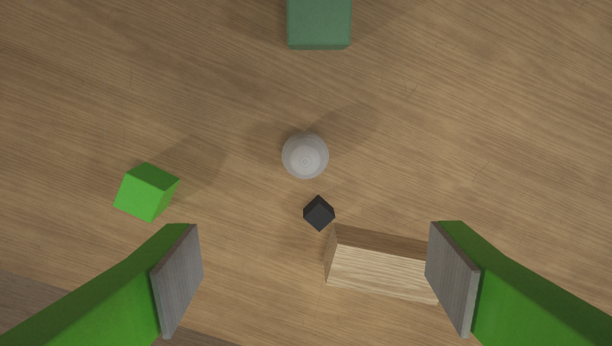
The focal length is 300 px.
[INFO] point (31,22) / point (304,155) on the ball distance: 243 mm
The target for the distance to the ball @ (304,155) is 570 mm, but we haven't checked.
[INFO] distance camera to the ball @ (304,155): 233 mm
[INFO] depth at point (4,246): 301 mm
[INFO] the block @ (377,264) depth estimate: 262 mm
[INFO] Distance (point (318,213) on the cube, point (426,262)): 163 mm
